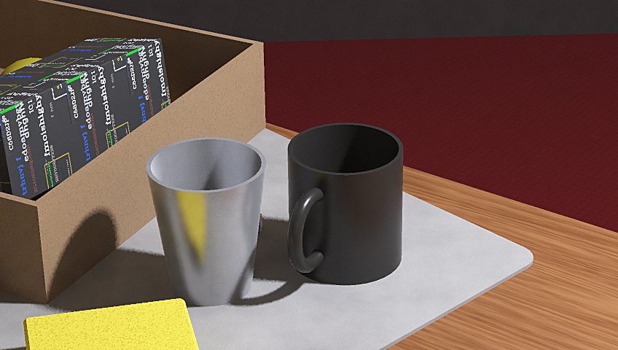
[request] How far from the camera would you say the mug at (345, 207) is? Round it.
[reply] 110 centimeters
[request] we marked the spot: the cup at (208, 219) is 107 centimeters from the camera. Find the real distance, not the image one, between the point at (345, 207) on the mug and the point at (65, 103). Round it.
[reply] 23 centimeters
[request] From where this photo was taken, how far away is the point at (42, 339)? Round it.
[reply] 103 centimeters
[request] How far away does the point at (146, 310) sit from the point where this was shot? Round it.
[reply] 106 centimeters
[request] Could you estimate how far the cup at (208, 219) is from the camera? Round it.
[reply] 107 centimeters
